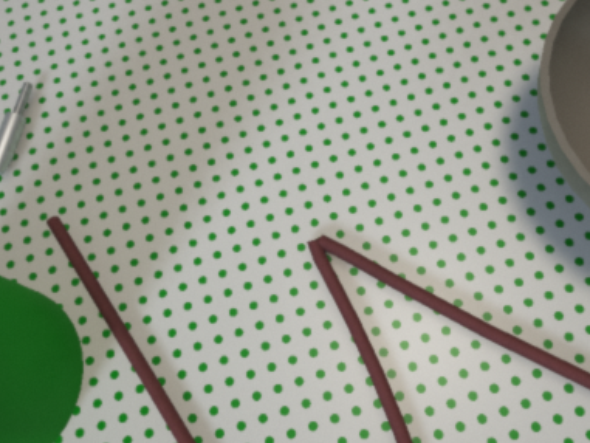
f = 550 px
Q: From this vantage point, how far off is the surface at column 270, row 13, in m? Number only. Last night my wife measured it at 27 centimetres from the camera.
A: 0.27
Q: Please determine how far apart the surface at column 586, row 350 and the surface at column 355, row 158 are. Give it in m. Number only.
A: 0.118
